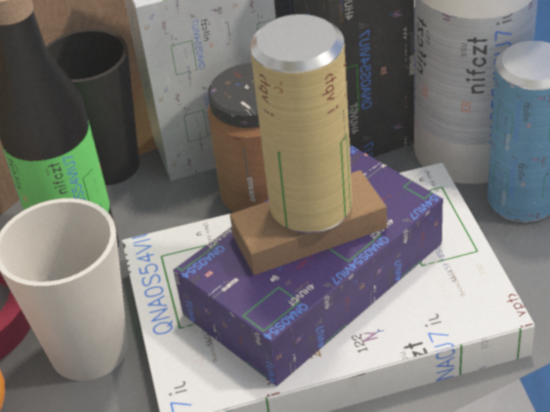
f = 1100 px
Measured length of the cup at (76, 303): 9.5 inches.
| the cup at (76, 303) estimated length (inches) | 9.5 |
